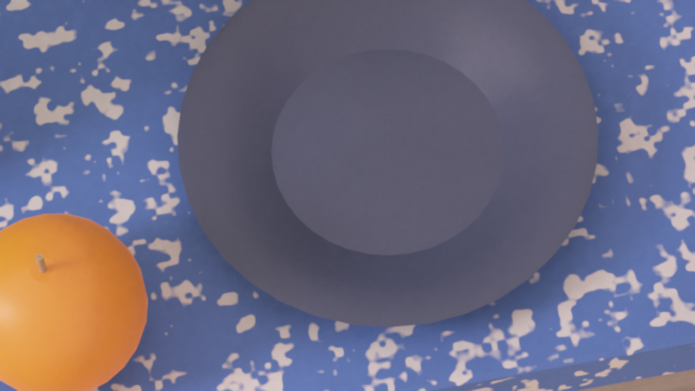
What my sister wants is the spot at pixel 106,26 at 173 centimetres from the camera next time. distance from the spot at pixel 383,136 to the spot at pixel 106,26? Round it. 12 centimetres.
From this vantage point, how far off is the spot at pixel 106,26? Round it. 88 centimetres.
